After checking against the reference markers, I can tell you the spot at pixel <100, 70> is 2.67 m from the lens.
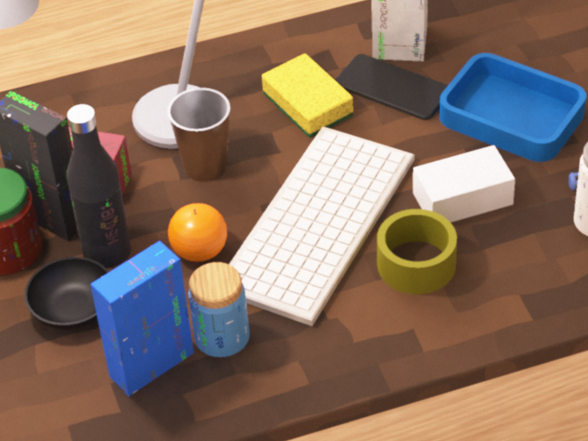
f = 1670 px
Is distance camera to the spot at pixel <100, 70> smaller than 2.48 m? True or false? false
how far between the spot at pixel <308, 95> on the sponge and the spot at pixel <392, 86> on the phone 0.14 m
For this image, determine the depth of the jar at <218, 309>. 2.18 m
